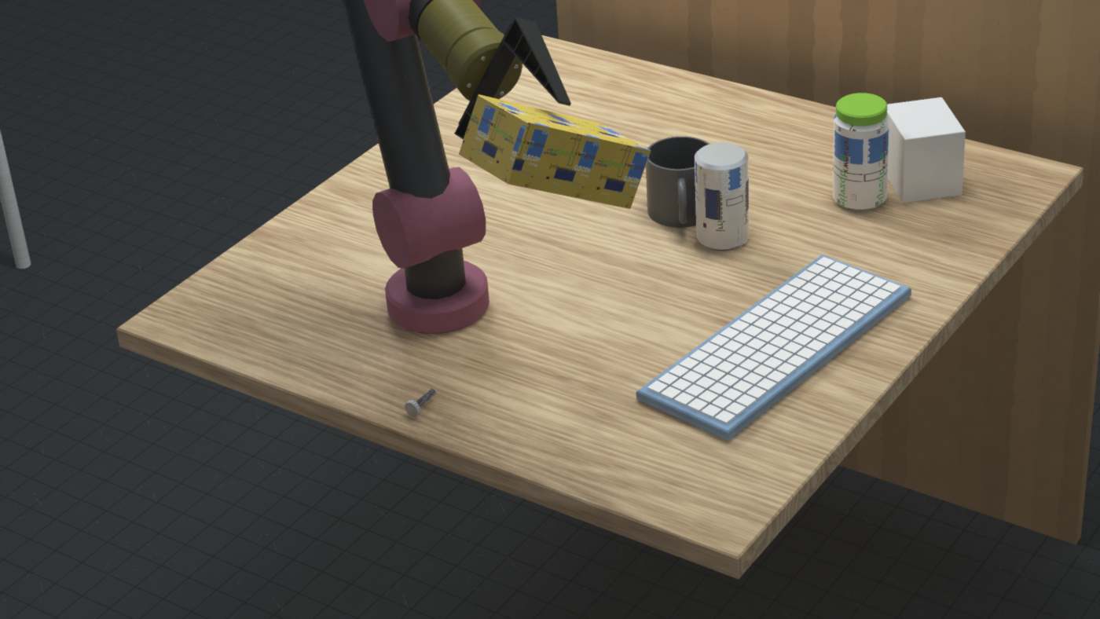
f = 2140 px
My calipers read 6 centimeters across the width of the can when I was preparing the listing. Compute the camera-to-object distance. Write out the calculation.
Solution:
Real span ≈ 6.0 cm, as given
Edge pixels: (695, 196), (748, 196)
Apparent span = 748 - 695 = 53 px
Depth = focal length × real span / apparent span = 2140 × 6.0 / 53 = 242.3 cm
